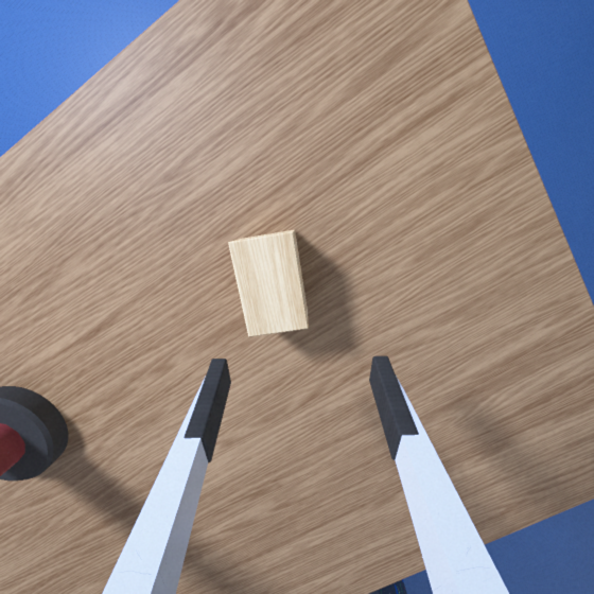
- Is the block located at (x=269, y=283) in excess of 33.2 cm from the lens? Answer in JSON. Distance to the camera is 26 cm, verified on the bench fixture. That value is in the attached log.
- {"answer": false}
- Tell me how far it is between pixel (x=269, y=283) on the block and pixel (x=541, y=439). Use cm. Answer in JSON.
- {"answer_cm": 40.7}
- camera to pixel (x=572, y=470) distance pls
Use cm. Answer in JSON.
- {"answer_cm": 38.1}
